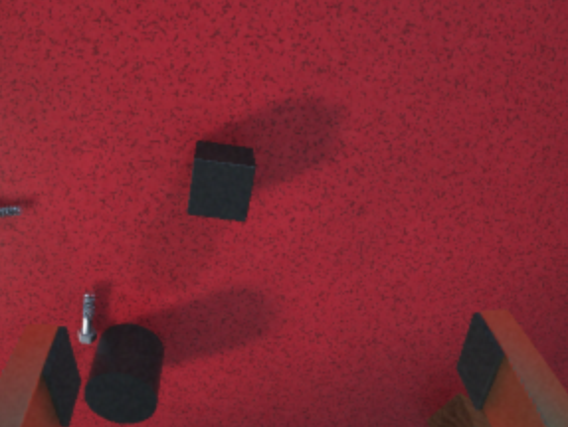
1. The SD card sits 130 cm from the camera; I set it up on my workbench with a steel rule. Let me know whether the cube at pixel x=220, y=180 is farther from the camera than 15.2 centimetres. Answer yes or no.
yes
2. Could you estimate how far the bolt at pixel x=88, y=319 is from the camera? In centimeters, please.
The distance from the camera to the bolt at pixel x=88, y=319 is 26.2 centimetres.
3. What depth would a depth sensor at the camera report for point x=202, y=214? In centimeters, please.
Seen from the camera, point x=202, y=214 lies at a depth of 22.1 centimetres.
